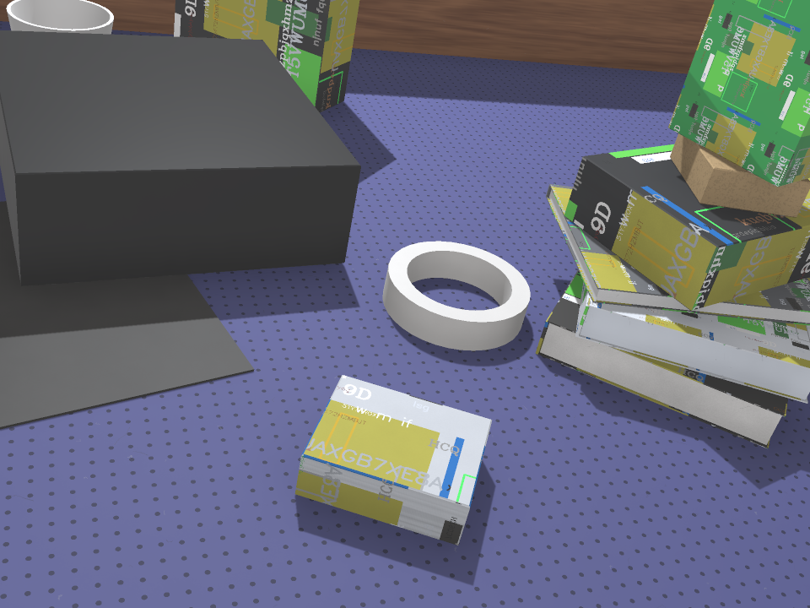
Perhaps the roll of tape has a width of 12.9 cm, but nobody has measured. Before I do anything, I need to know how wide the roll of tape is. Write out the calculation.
Distance ≈ 63.7 cm
Edges: (387, 277), (524, 314)
Apparent size = sqrt((524 - 387)^2 + (314 - 277)^2) = 142 px
Focal length ≈ 930 px
Actual size = distance * apparent size / focal length = 63.7 * 142 / 930 = 9.7 cm
